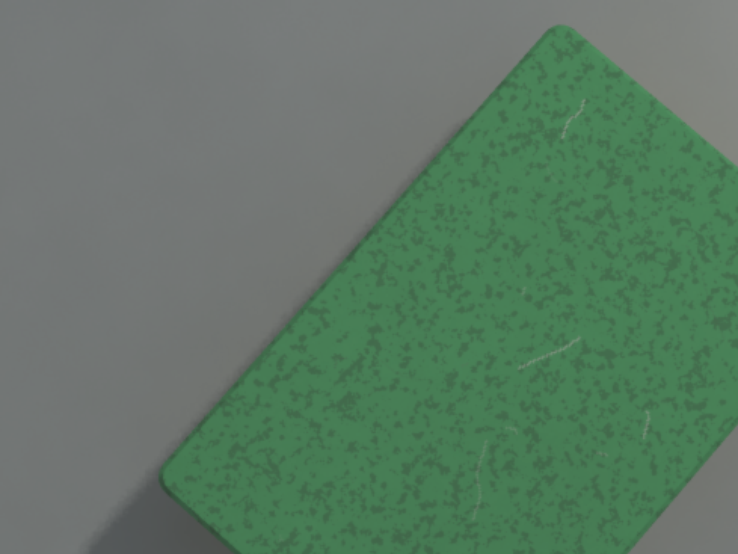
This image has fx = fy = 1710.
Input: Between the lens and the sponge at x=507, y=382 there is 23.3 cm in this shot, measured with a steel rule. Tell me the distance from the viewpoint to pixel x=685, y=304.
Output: around 23.3 cm
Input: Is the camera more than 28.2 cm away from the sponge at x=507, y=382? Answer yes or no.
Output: no
